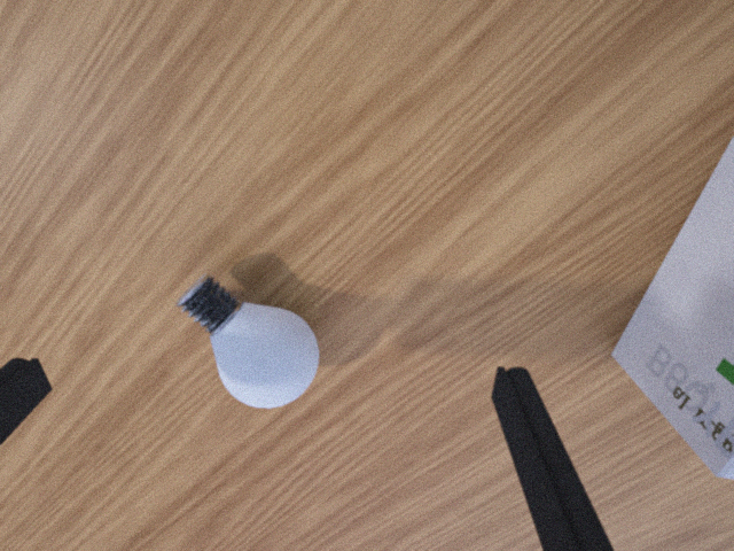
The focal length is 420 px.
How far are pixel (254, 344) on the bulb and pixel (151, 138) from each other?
5.7 centimeters
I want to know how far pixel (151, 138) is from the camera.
10.4 centimeters
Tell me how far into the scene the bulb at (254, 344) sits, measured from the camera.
10.3 centimeters
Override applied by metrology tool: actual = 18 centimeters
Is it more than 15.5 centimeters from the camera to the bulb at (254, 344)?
Yes
